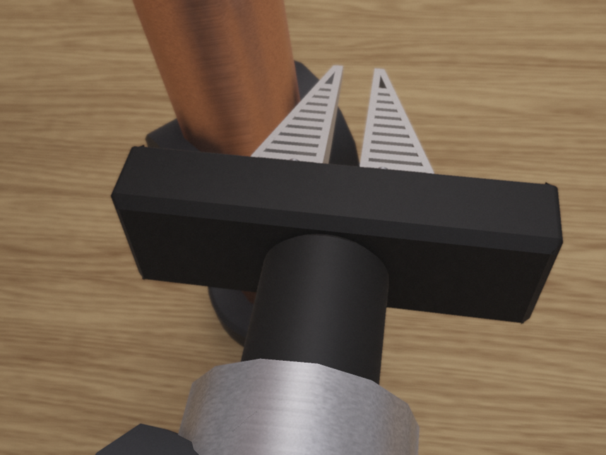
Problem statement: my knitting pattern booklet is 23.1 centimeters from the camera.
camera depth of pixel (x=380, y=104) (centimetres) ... 30.5
